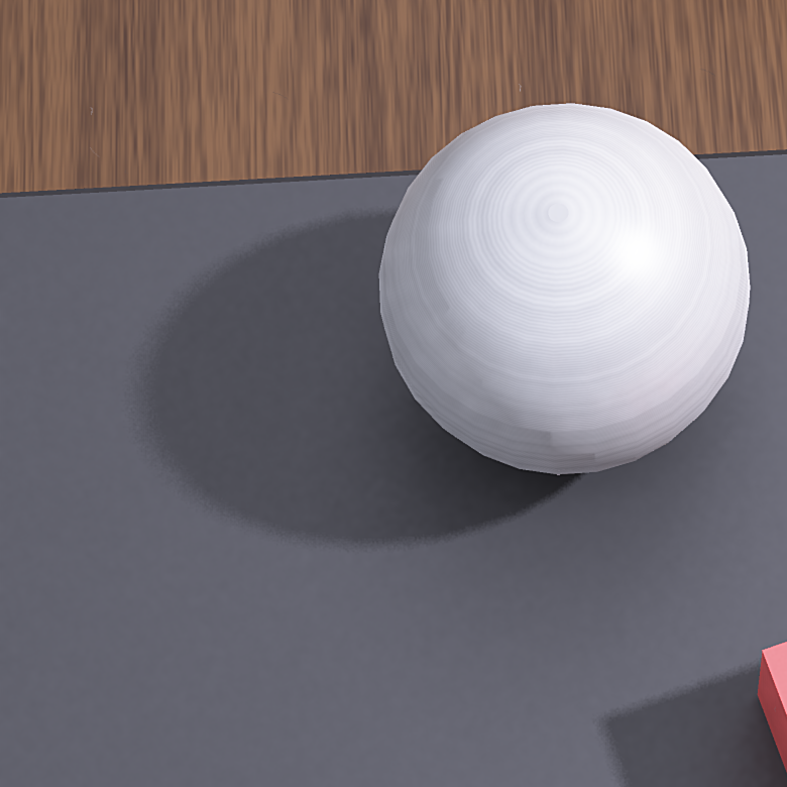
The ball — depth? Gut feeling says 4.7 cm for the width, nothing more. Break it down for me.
Actual size ~ 6.5 cm
Opposite edges: (381, 300), (749, 277)
Size in pixels = sqrt((749 - 381)**2 + (300 - 277)**2) = 369 px
Focal length ~ 2910 px
Distance from the camera = focal length * actual size / size in pixels = 2910 * 6.5 / 369 = 51.3 cm
